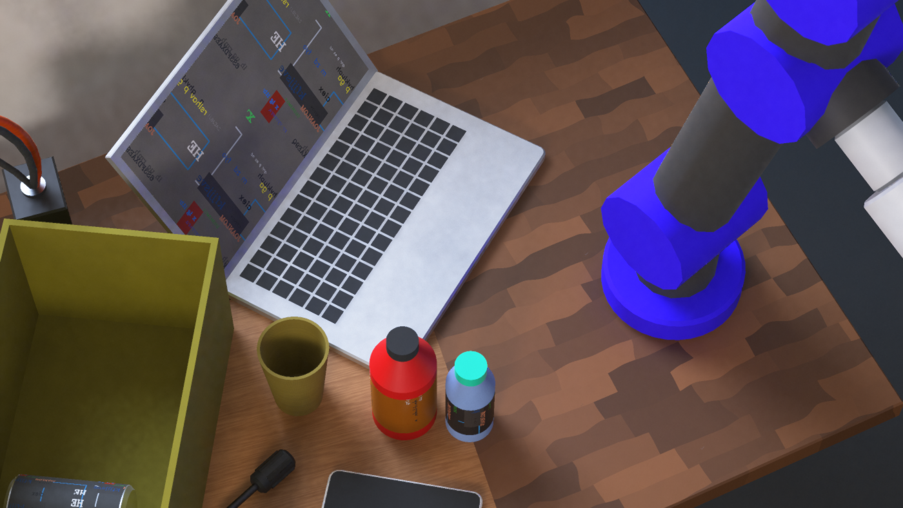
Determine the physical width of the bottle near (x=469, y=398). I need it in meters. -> 0.05
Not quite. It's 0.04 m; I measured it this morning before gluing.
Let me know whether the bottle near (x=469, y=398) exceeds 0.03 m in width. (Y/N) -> Y
